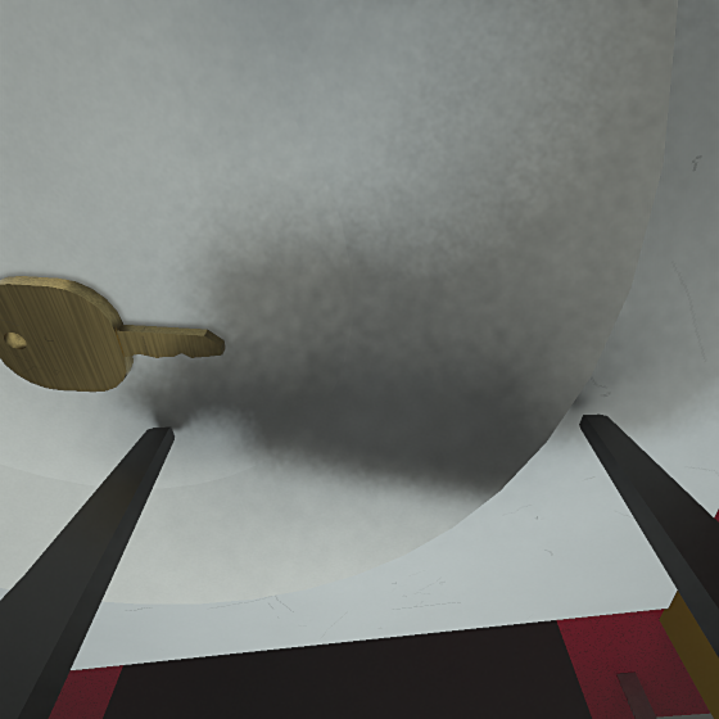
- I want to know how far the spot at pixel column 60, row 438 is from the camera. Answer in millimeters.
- 99 mm
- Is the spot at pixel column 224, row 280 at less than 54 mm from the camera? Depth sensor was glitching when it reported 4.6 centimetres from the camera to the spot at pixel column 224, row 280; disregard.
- No
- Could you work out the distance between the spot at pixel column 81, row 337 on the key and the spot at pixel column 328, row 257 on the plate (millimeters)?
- 51 mm
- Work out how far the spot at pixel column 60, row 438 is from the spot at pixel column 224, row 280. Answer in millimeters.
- 65 mm
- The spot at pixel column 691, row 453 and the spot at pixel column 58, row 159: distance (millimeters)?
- 159 mm
